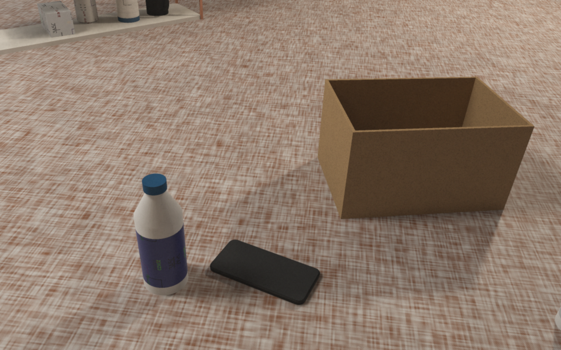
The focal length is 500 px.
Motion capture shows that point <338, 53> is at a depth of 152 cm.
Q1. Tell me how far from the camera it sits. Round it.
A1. That's given as 152 cm.

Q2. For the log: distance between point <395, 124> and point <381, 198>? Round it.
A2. Straight line: 22 cm.

